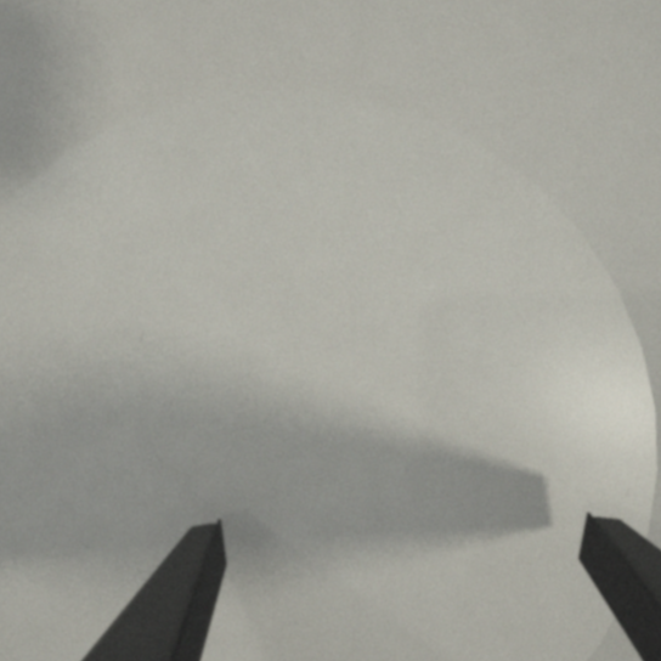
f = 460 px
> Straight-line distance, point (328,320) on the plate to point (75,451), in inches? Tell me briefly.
It's about 2 in.
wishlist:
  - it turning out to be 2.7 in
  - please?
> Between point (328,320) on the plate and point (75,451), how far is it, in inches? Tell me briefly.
approx 2 in
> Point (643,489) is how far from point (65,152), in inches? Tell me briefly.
Around 4.7 in, point to point.
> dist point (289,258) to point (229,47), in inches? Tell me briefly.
Just about 1.4 in.
